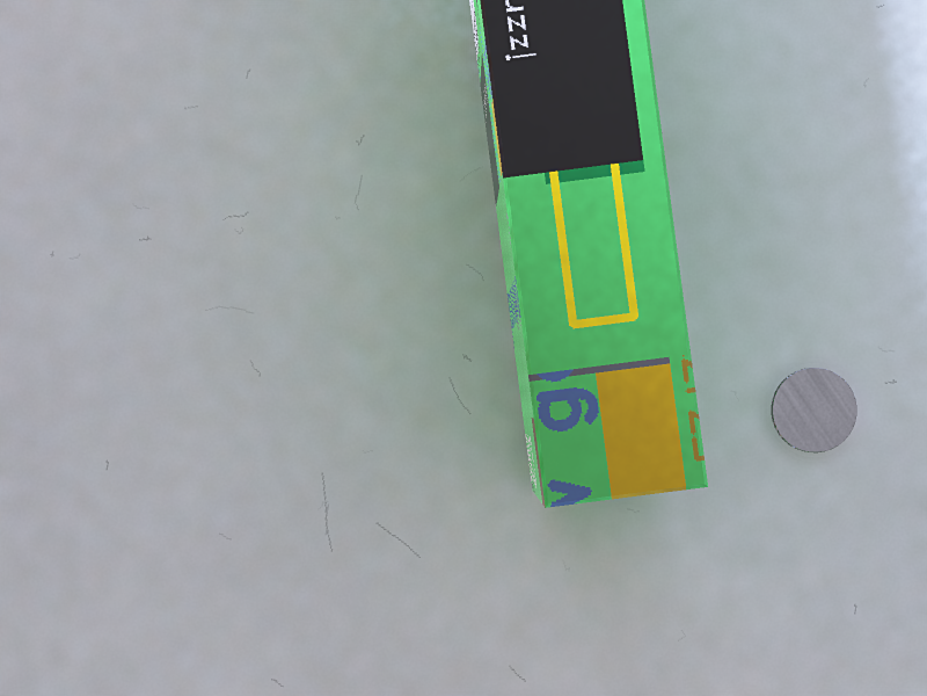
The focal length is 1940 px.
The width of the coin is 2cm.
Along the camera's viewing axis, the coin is 45cm out.
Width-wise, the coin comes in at 2cm.
